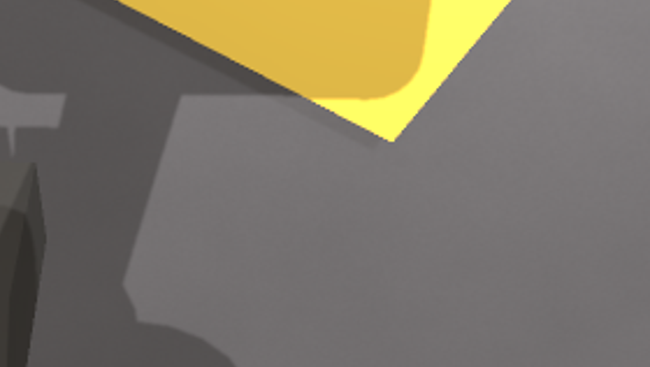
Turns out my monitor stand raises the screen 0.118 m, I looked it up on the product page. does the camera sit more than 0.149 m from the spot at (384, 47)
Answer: no
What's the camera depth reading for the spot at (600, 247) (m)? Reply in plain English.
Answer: I'd estimate 0.144 m.
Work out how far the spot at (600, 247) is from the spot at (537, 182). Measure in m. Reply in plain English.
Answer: I'd say 0.018 m.
